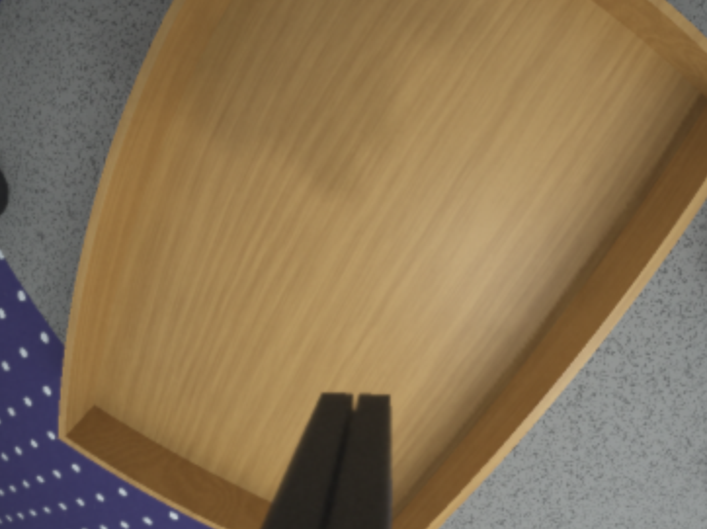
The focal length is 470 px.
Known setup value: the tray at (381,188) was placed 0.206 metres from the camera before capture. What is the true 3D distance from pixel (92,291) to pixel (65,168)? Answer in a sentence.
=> The distance from pixel (92,291) to pixel (65,168) is 0.076 metres.
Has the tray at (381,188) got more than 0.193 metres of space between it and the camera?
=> yes
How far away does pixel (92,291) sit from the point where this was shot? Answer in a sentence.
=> Pixel (92,291) sits 0.214 metres from the camera.
